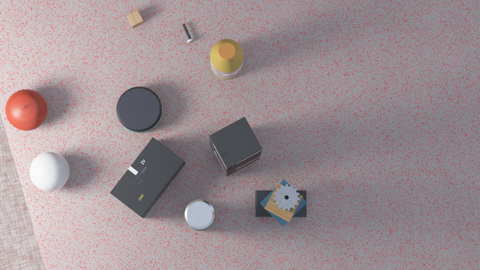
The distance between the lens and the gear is 223 cm.
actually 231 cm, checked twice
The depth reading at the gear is 231 cm.
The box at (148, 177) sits 243 cm from the camera.
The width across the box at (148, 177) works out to 8 cm.
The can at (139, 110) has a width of 9 cm.
